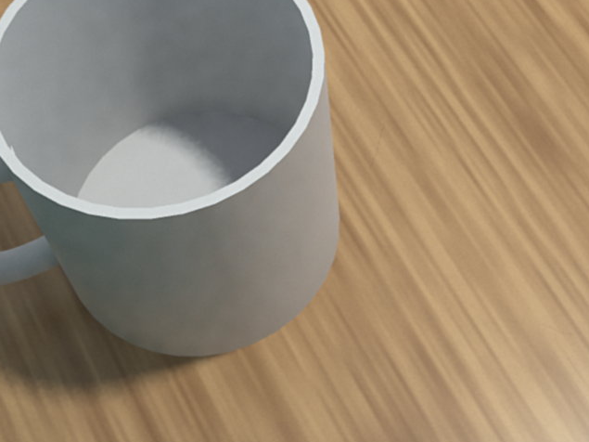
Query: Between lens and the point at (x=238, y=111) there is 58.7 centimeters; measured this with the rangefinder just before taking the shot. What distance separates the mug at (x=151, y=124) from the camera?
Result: 59 centimeters from the camera.
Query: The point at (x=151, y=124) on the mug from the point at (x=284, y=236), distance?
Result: Straight line: 13.8 centimeters.
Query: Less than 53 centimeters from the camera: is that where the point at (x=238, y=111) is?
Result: no
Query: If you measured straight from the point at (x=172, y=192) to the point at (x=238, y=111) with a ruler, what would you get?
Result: It comes to 5.1 centimeters.
